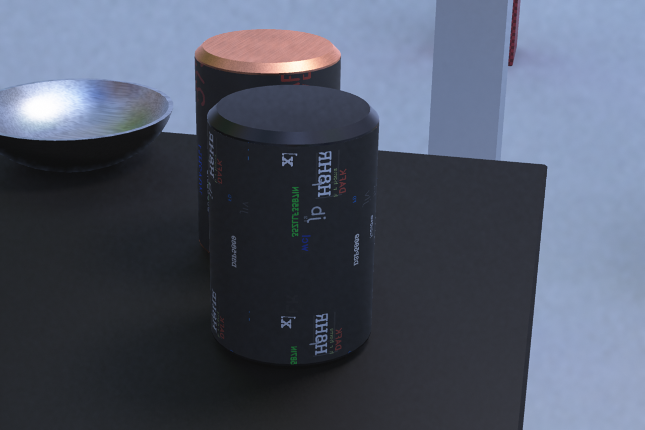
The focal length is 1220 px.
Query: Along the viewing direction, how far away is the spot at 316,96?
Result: About 53.5 centimetres.
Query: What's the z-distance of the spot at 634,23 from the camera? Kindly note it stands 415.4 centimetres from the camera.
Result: 415.4 centimetres.
